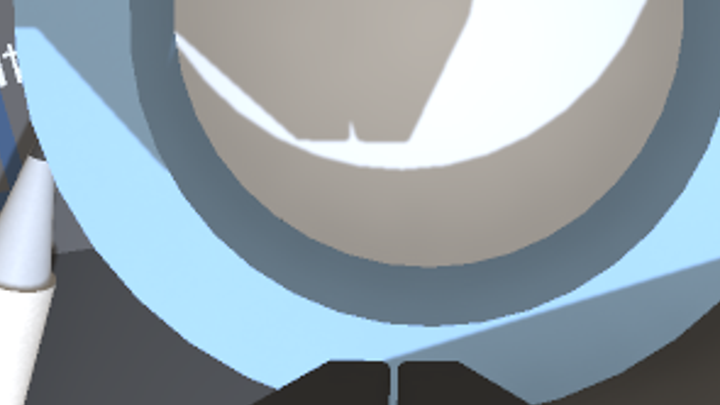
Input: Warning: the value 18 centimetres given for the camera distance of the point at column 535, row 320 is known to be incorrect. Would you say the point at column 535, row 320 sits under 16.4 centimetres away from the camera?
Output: yes
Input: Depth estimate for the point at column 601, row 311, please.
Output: about 13 centimetres
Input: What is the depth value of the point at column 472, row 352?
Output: about 13.3 centimetres
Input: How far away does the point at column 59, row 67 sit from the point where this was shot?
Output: about 12.5 centimetres
